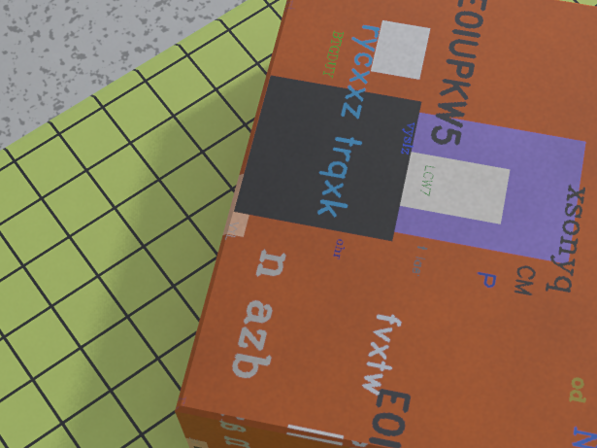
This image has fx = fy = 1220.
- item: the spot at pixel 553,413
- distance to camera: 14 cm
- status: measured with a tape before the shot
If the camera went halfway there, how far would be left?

7 cm.

